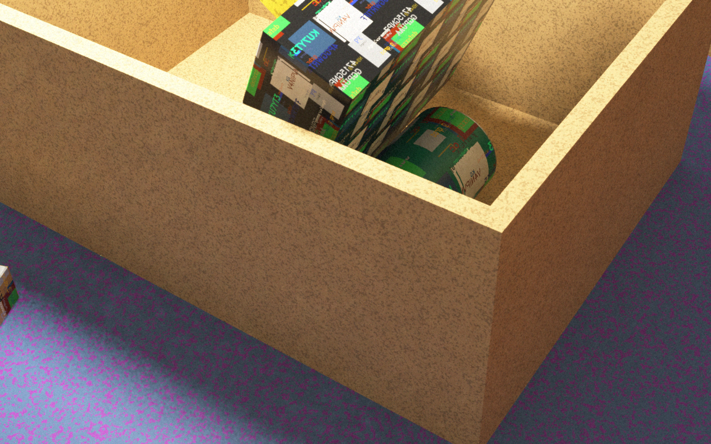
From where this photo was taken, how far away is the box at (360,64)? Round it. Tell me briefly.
I'd estimate 0.49 m.

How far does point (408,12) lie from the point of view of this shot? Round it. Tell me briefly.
Approximately 0.52 m.

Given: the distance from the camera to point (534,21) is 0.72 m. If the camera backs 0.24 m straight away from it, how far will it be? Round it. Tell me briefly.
It works out to 0.96 m.

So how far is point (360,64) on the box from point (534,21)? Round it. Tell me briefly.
I get 0.27 m.

